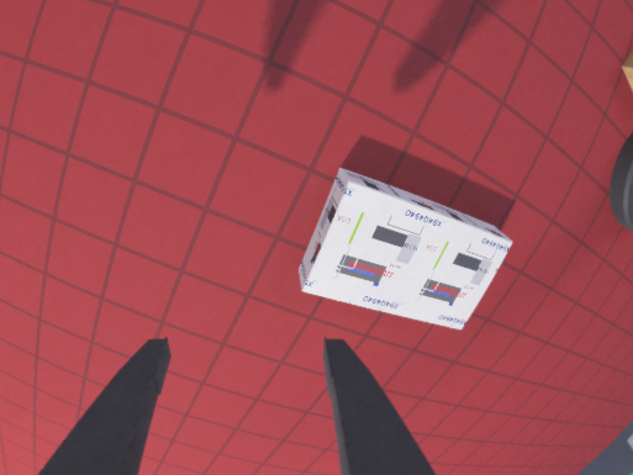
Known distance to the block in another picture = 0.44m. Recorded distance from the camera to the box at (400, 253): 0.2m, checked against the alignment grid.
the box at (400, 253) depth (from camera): 0.2m
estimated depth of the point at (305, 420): 0.284m
